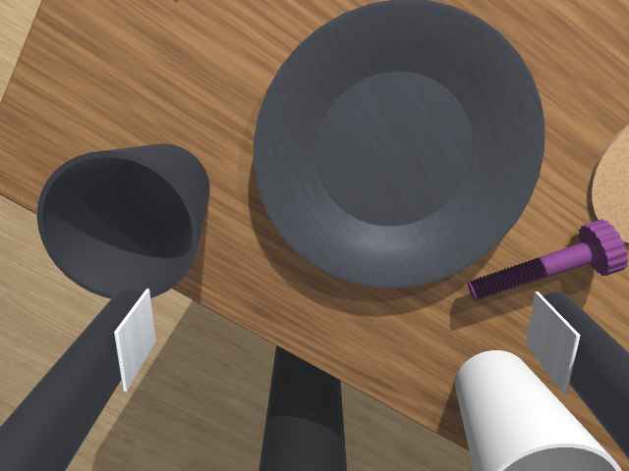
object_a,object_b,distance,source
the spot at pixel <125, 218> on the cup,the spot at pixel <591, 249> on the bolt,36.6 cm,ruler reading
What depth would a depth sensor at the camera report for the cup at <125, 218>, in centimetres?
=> That's 37.5 cm.
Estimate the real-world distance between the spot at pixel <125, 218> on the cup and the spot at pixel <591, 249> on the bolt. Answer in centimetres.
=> From what you told me, 36.6 cm.
